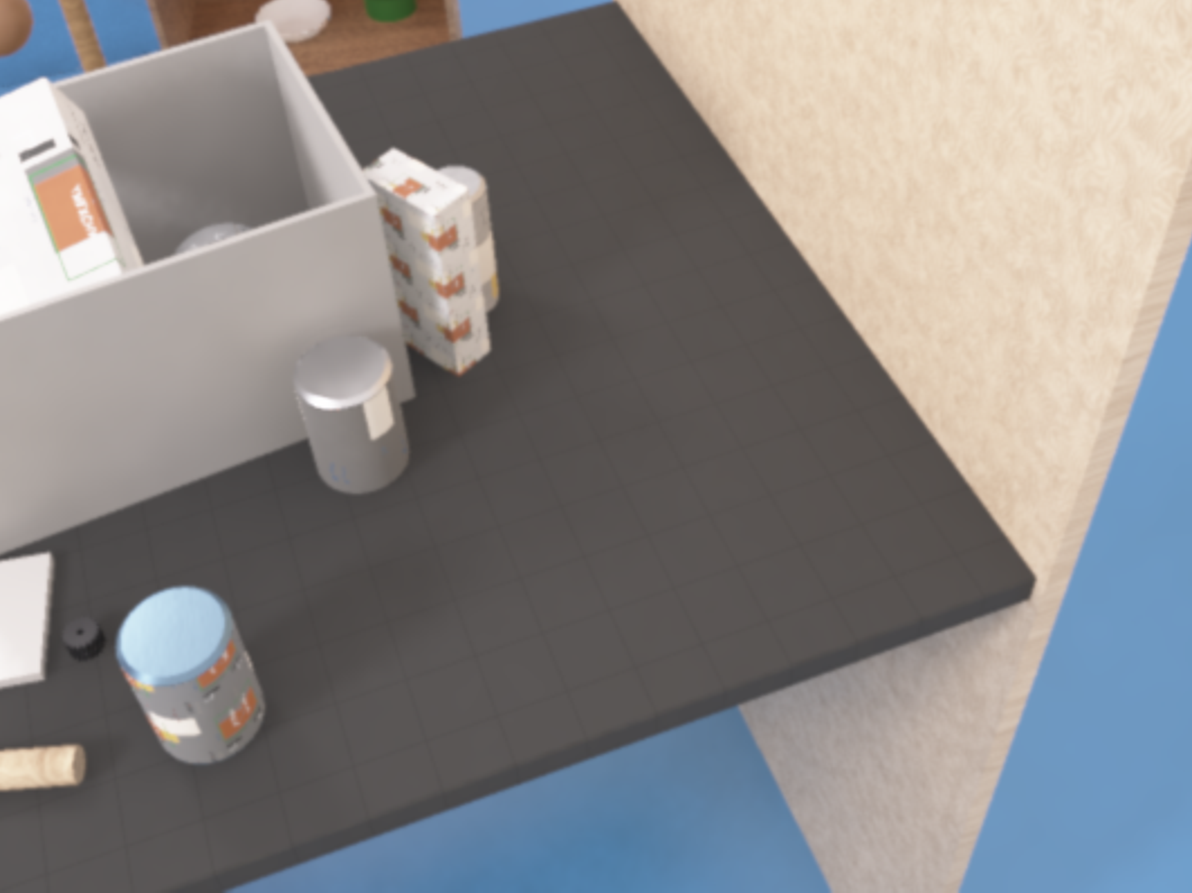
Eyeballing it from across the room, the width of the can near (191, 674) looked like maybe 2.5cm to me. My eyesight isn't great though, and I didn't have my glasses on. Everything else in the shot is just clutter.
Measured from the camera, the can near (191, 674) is 88.8cm away.
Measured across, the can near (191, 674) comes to 7.2cm.
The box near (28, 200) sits 102.9cm from the camera.
